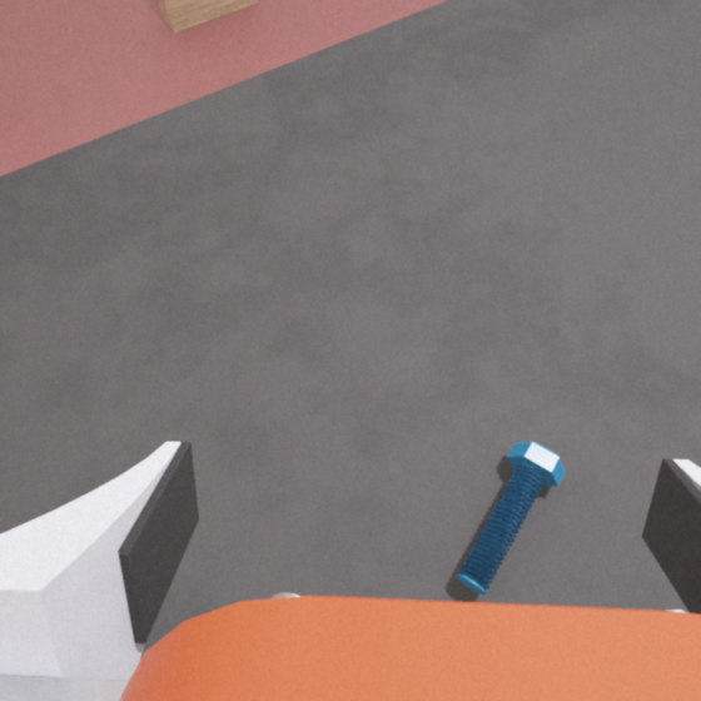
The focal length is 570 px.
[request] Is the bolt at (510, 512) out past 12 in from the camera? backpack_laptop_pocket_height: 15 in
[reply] no
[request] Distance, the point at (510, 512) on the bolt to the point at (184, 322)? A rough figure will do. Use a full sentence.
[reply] The vector from the point at (510, 512) on the bolt to the point at (184, 322) has a length of 7 in.
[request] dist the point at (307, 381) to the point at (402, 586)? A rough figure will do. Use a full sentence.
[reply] Taking depth into account, the point at (307, 381) and the point at (402, 586) are 4 in apart.
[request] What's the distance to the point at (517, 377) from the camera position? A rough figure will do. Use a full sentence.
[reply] Measured from the camera, the point at (517, 377) is 10 in away.
